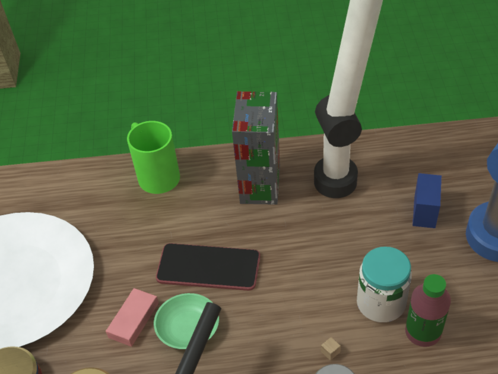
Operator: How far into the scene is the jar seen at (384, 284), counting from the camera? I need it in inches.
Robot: 41.6 inches.
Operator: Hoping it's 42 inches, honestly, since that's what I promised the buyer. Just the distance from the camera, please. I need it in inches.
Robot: 41.6 inches.
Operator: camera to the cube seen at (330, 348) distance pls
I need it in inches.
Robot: 42.8 inches.
